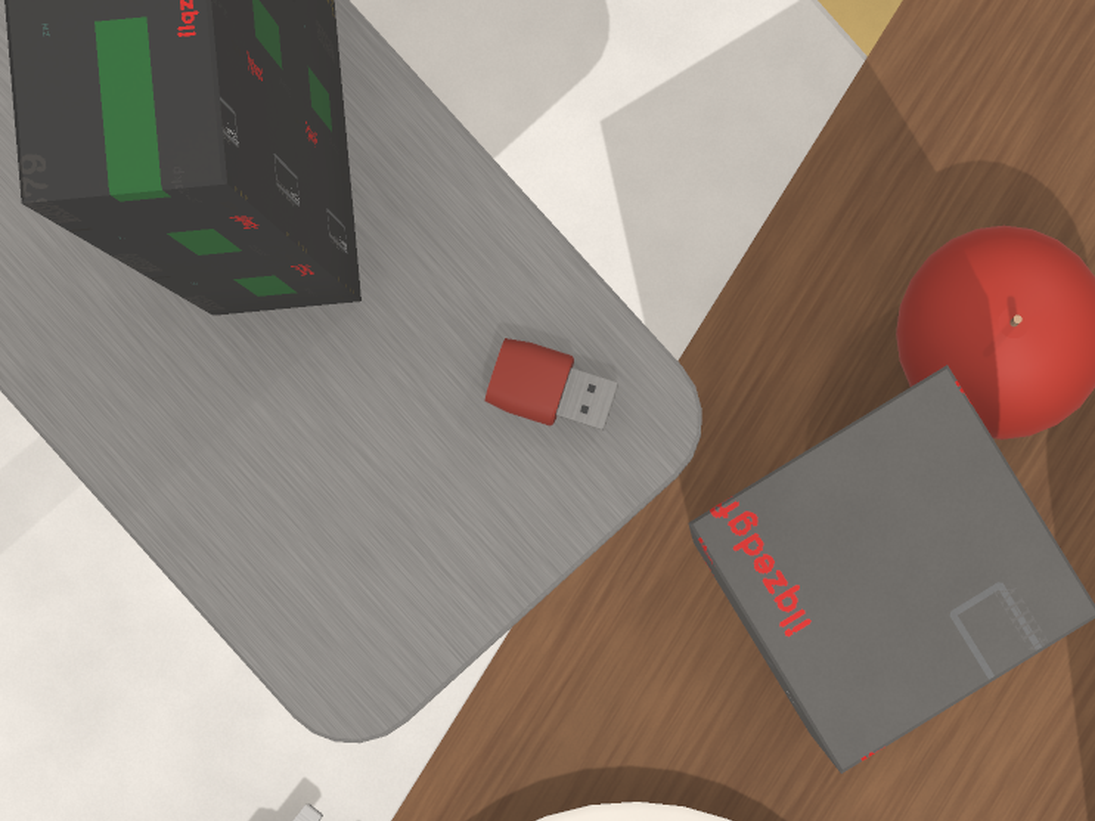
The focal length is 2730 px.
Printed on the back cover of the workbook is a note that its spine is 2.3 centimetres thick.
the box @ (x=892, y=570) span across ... 7.6 centimetres
